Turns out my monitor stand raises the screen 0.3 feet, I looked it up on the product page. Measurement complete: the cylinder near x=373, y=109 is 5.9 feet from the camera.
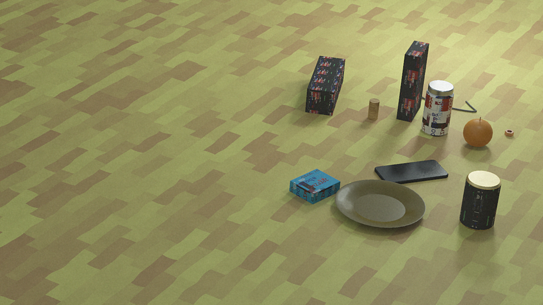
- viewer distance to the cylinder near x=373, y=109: 5.9 feet
